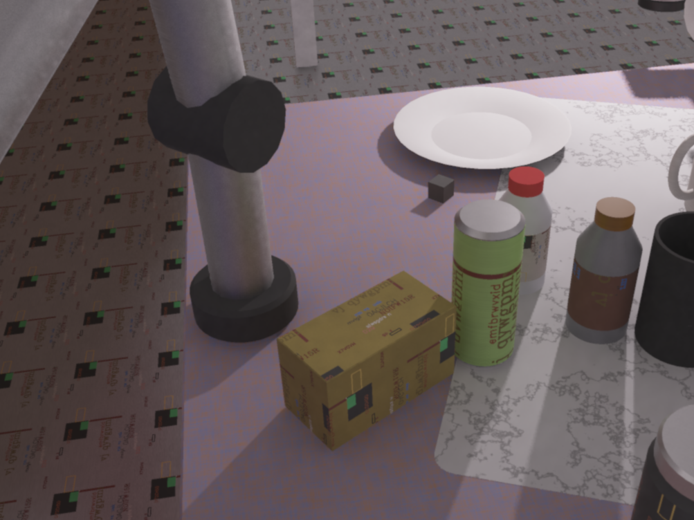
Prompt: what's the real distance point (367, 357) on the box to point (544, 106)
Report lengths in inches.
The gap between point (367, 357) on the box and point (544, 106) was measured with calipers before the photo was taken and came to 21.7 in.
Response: 21.7 in

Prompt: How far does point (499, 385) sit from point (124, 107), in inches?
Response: 112.9 in

